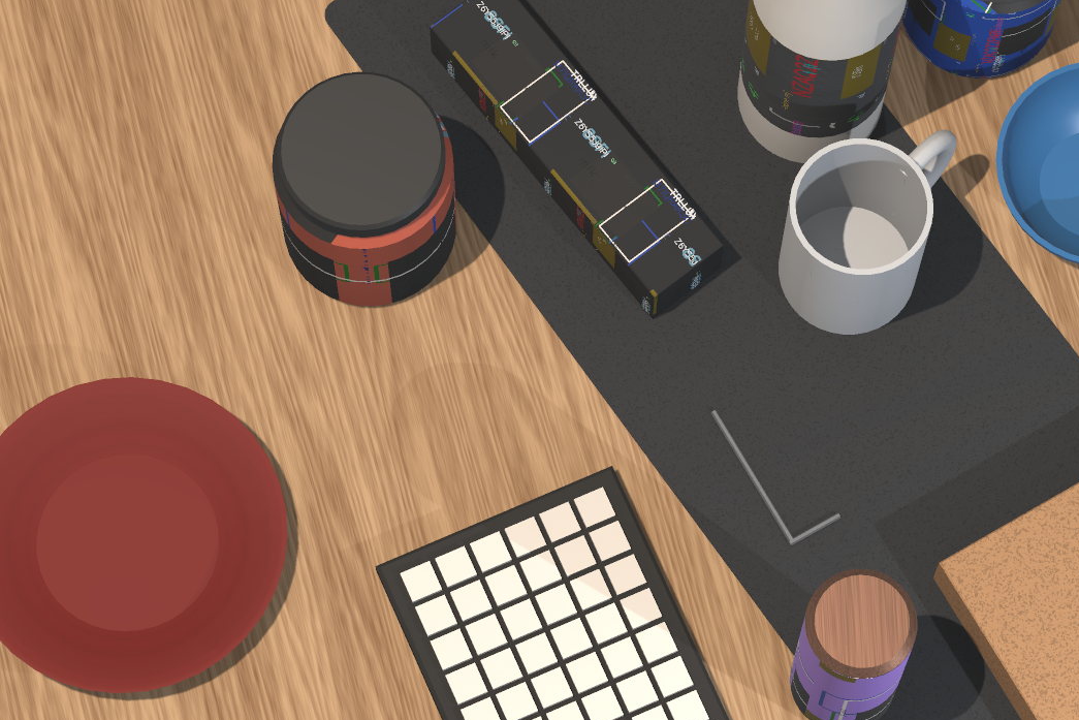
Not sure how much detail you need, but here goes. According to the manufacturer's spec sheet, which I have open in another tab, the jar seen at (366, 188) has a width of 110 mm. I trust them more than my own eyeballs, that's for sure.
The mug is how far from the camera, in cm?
274 cm from the camera.
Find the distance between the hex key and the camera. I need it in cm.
270 cm.
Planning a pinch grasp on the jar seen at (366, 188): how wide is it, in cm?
11 cm wide.
